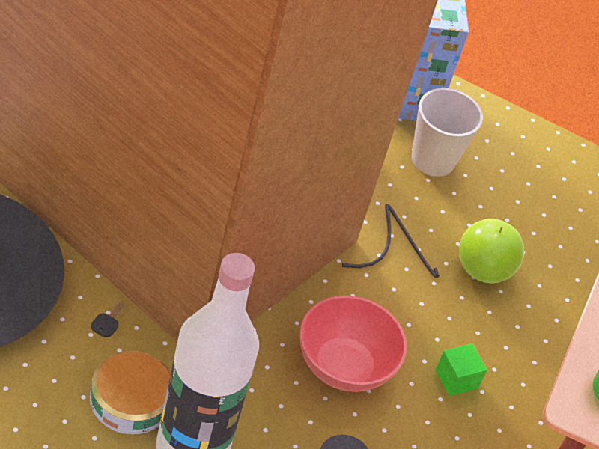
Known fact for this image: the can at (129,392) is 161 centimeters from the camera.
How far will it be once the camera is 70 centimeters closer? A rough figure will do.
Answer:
91 centimeters
